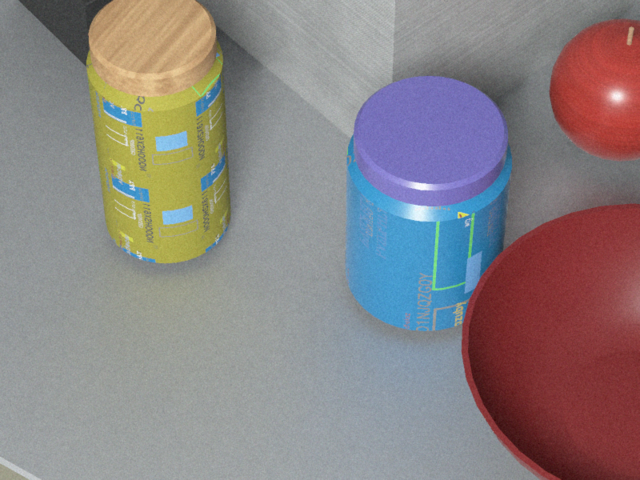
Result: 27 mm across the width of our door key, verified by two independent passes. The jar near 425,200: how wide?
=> About 74 mm
